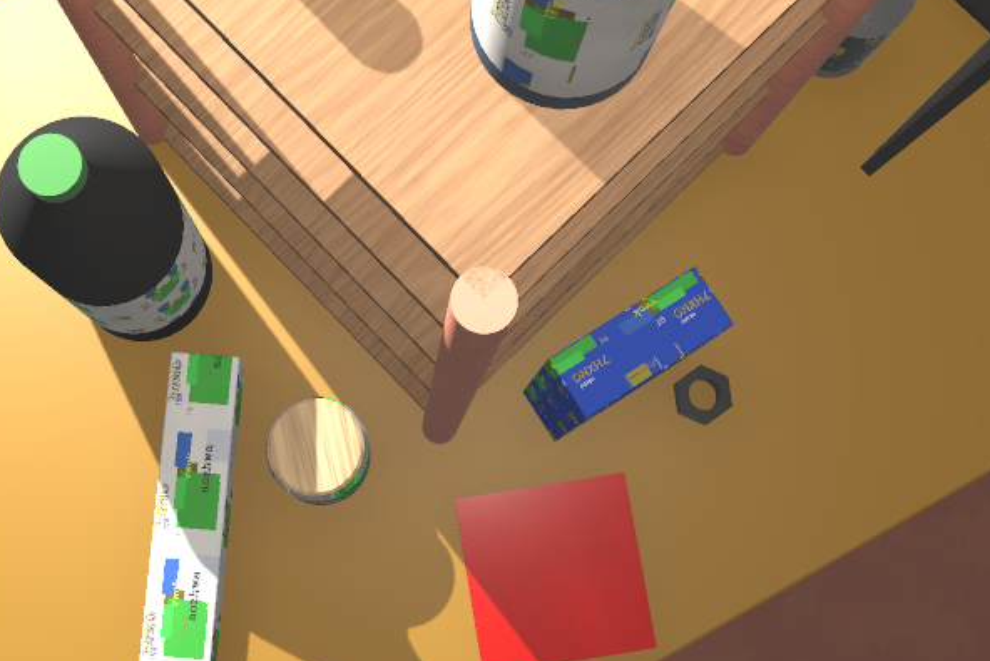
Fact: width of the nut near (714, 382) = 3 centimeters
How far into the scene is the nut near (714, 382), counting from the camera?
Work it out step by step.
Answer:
True size ≈ 3.0 cm (as stated)
Endpoints: (680, 412), (726, 377)
Size in pixels = √((726 − 680)² + (412 − 377)²) = 58 px
Focal length ≈ 1710 px
Distance = focal length × true size / size in pixels = 1710 × 3.0 / 58 = 88.4 cm
